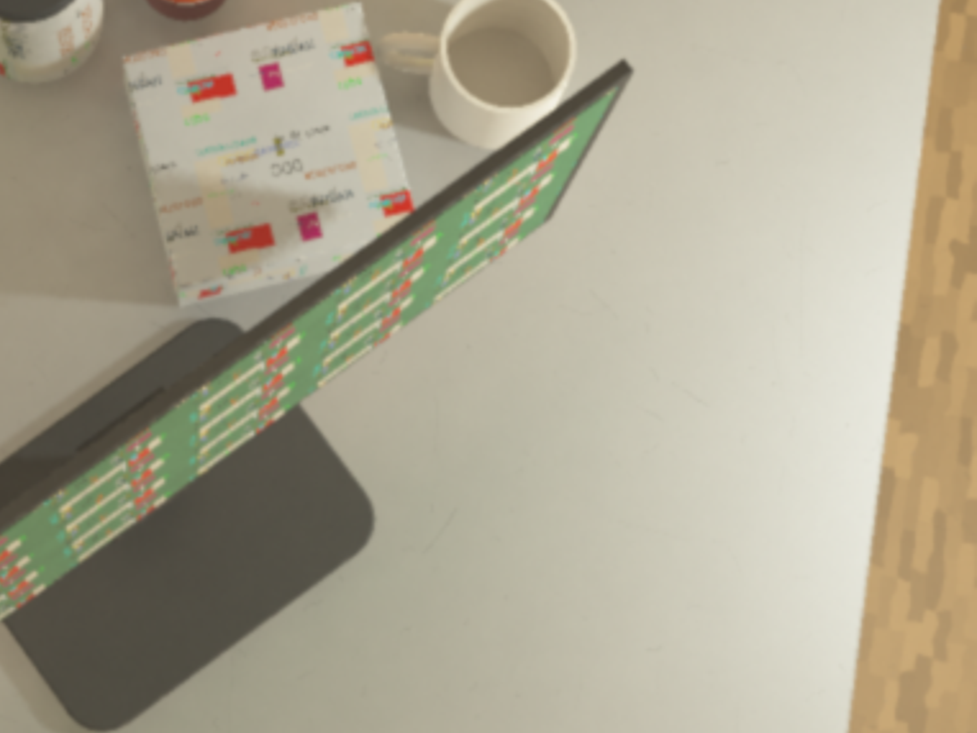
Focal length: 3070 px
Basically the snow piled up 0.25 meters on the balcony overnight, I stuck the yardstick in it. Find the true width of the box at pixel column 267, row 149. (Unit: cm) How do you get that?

Distance from the camera ≈ 181.9 cm
Endpoints: (149, 182), (390, 123)
Apparent size = √((390 − 149)² + (182 − 123)²) = 248 px
Physical size = distance from the camera × apparent size / focal length = 181.9 × 248 / 3070 = 14.7 cm
